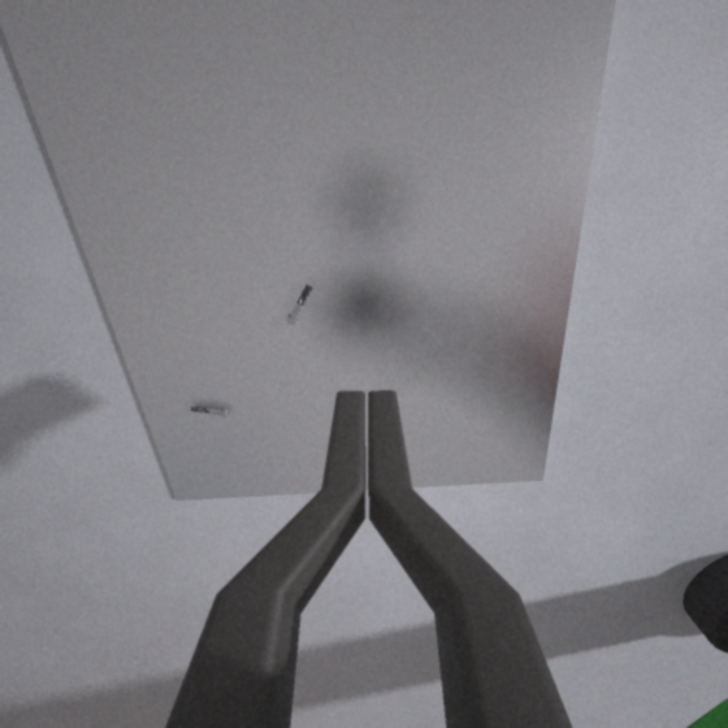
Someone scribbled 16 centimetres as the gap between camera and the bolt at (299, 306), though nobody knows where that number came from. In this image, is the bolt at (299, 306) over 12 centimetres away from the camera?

yes

